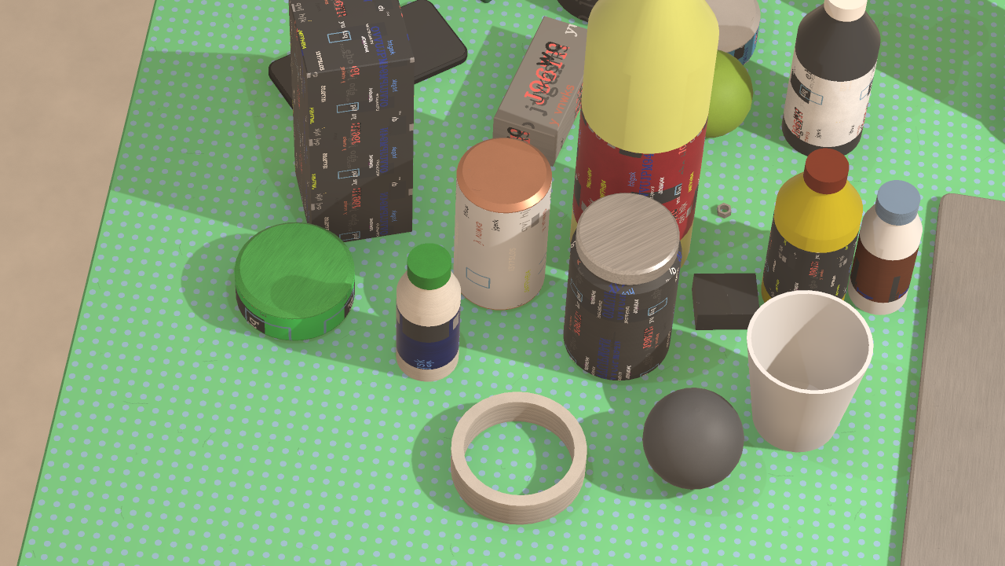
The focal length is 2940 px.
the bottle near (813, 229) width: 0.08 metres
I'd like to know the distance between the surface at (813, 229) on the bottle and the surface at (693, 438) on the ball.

0.23 metres.

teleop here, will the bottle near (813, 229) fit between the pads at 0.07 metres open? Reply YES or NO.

NO.

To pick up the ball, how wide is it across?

0.09 metres.

